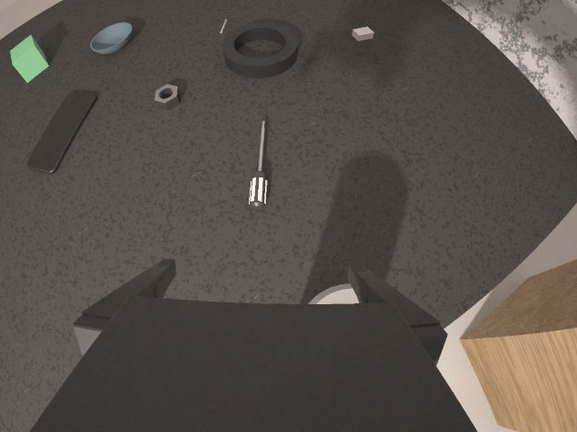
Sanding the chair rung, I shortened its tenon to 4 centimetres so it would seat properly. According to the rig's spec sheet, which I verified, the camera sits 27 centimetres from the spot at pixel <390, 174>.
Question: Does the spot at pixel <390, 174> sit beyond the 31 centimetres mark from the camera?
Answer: no

